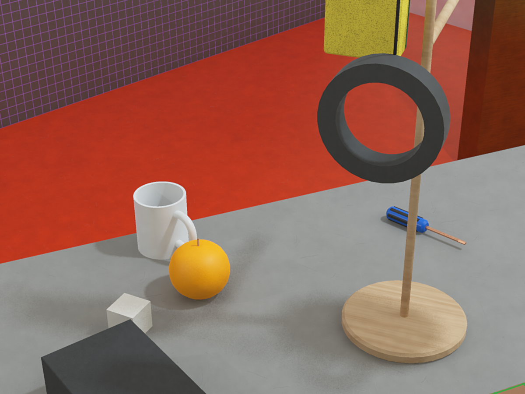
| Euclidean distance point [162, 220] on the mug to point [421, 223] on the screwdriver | 346 millimeters |
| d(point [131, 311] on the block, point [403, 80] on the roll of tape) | 455 millimeters |
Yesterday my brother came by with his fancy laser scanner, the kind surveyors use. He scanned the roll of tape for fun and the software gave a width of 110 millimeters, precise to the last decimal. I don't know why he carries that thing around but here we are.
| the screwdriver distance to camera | 1274 millimeters |
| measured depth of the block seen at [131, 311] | 1075 millimeters |
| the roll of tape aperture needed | 110 millimeters |
